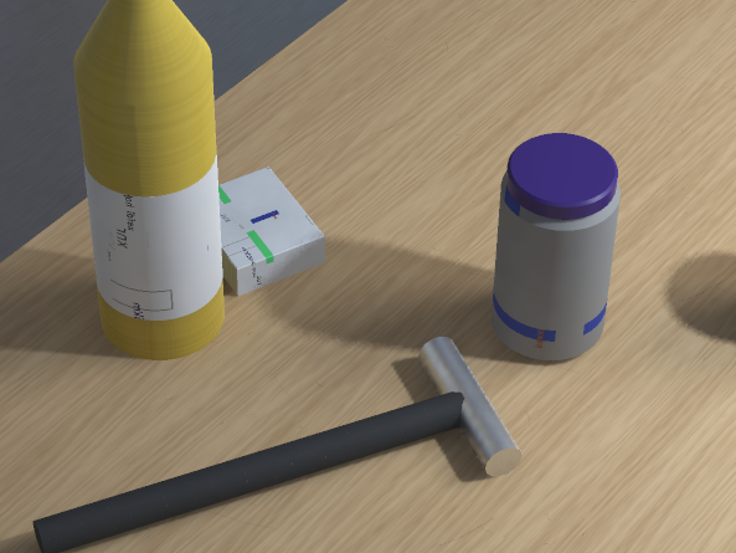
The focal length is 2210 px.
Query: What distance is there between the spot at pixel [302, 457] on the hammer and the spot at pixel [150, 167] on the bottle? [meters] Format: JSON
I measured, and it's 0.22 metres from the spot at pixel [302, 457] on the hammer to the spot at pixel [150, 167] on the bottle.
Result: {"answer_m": 0.22}
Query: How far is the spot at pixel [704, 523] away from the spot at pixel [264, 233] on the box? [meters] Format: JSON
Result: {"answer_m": 0.39}
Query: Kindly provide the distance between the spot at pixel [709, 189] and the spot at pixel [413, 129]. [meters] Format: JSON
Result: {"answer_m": 0.24}
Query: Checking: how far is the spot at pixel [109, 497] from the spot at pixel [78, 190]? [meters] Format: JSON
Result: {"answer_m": 1.42}
